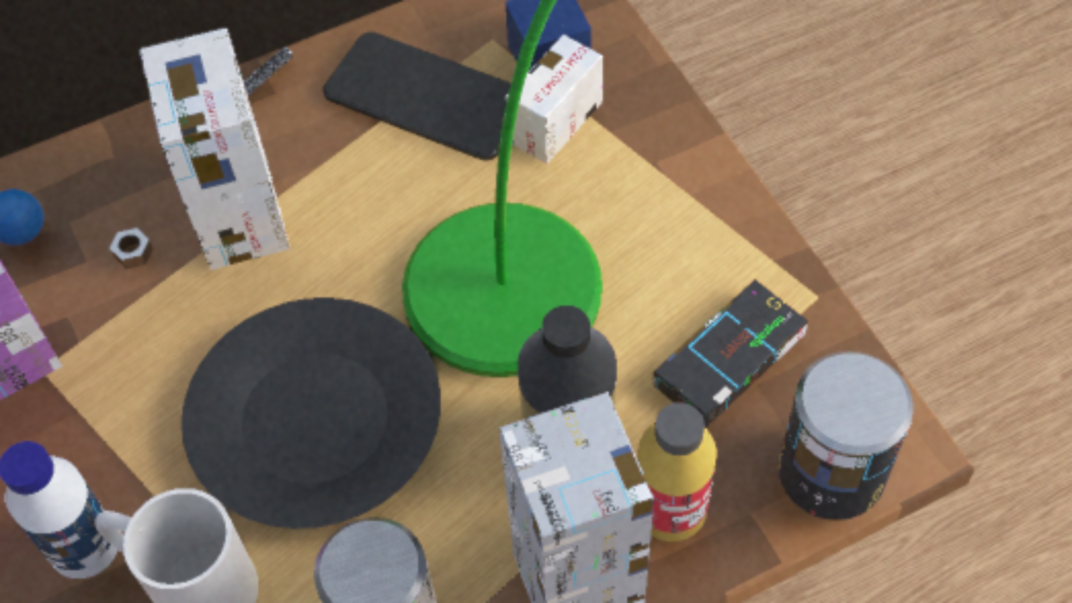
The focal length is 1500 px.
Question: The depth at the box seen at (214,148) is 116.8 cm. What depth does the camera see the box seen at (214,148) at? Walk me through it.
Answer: Depth = 116.8 cm (as stated)
No estimate is needed, so the answer is 116.8 cm.
